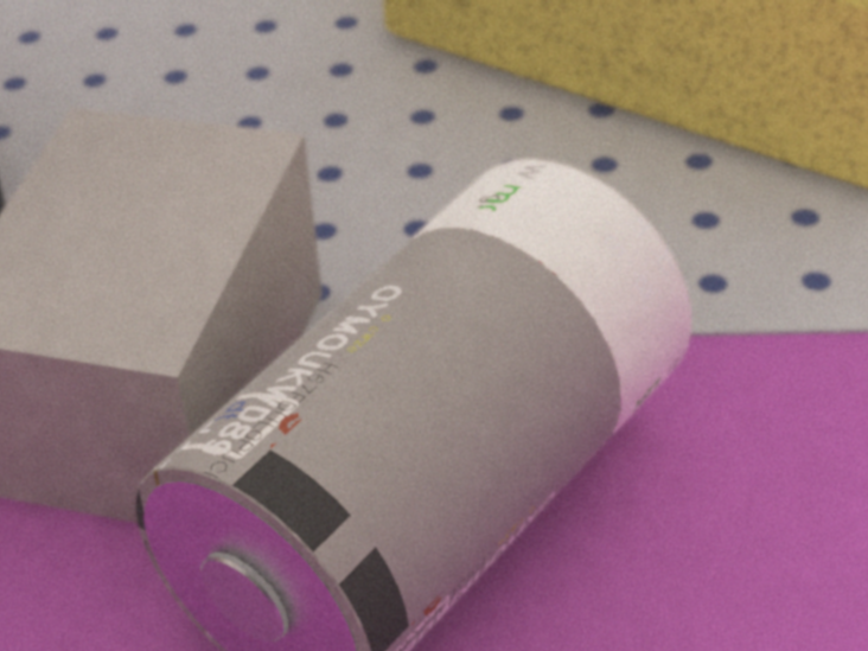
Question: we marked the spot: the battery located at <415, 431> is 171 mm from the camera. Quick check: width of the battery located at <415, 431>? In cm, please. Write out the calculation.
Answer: Depth ≈ 17.1 cm, as given
Opposite edges: (320, 321), (526, 527)
Span in the image = √((526 − 320)² + (527 − 321)²) = 291 px
Focal length ≈ 1820 px
Actual span = depth × span in the image ÷ focal length = 17.1 × 291 ÷ 1820 = 2.7 cm
